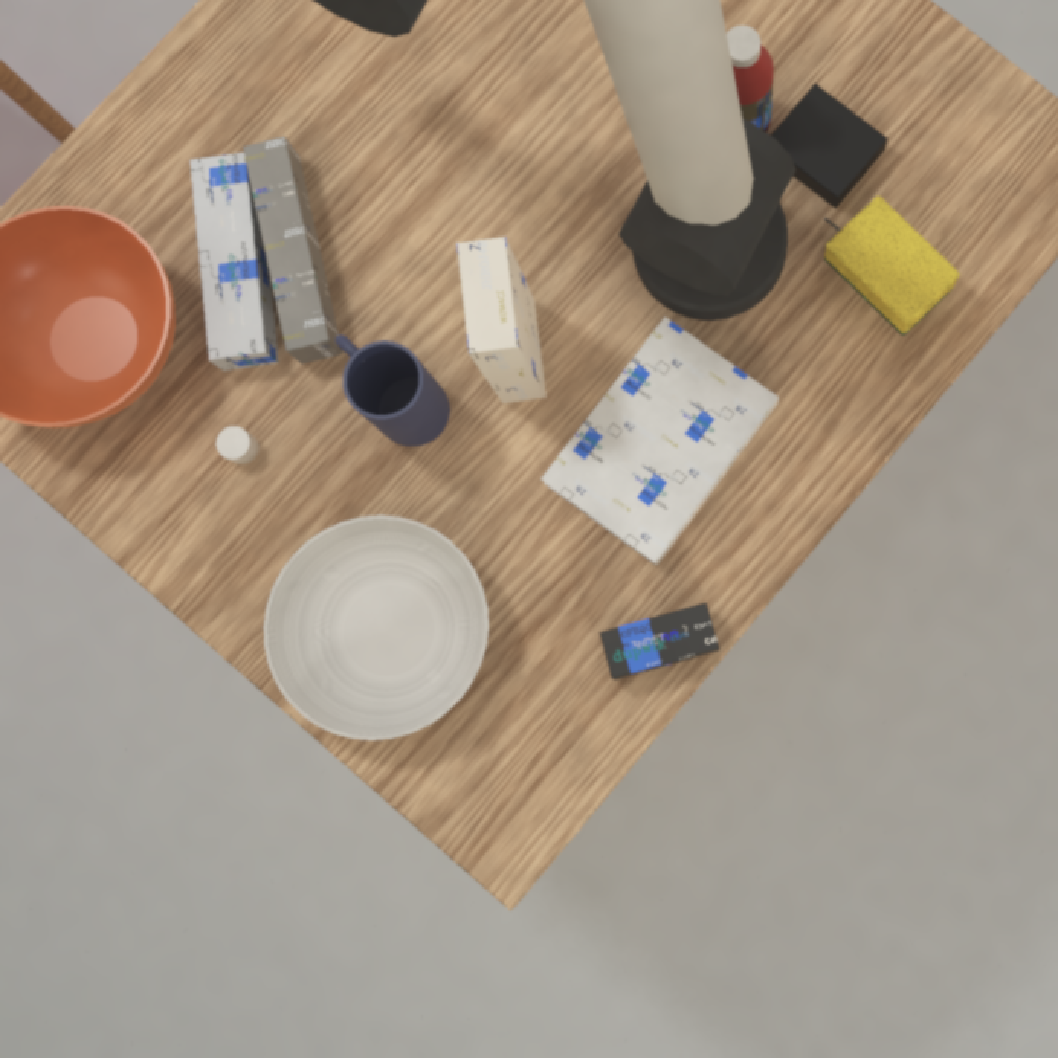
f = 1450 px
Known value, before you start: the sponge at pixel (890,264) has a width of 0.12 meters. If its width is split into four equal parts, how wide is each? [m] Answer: That would be 0.03 meters.
